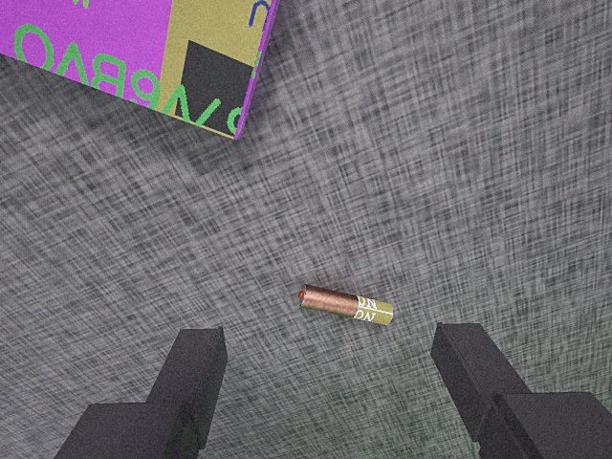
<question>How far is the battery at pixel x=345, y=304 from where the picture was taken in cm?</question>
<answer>13.9</answer>
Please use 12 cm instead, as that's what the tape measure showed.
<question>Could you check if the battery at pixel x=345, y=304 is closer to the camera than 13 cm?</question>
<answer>Yep.</answer>
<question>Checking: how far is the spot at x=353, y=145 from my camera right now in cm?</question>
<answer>10</answer>
